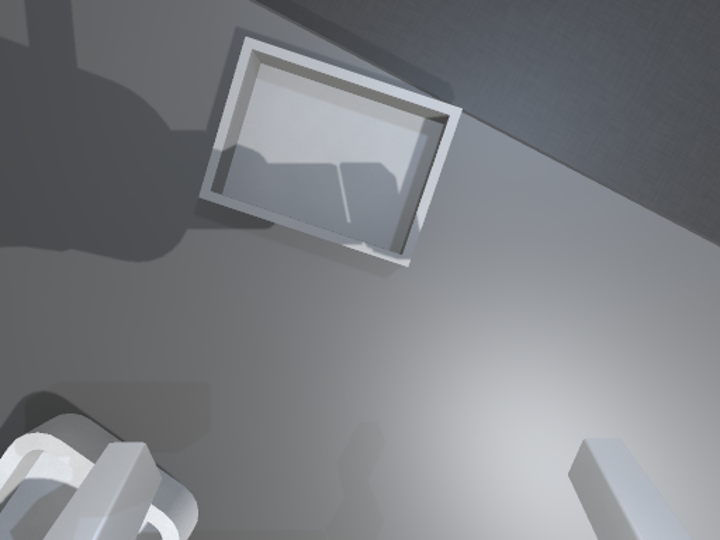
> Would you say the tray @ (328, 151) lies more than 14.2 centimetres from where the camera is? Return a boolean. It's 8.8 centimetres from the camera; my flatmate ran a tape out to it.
False
